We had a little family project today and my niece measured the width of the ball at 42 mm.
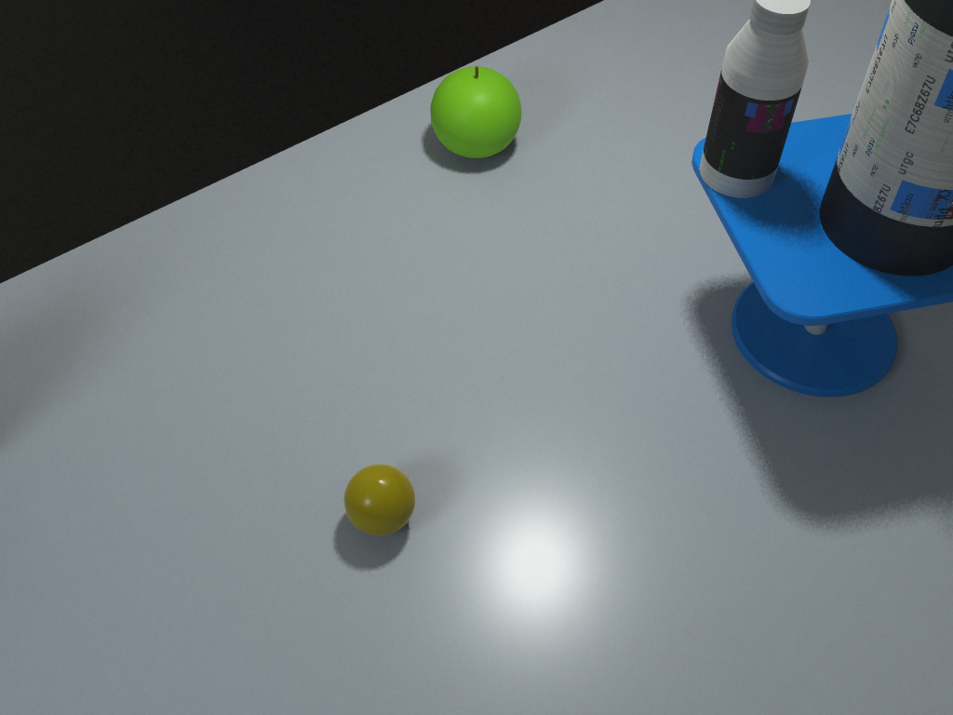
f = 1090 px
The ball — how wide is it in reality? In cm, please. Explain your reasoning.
True size: about 4.2 cm (as stated)
Answer: 4.2 cm
